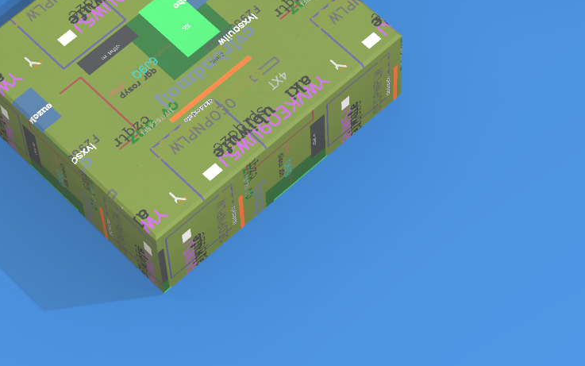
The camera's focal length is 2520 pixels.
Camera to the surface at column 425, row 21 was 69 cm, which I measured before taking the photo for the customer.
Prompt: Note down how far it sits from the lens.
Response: 69 cm

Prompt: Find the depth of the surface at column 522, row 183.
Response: 66.4 cm

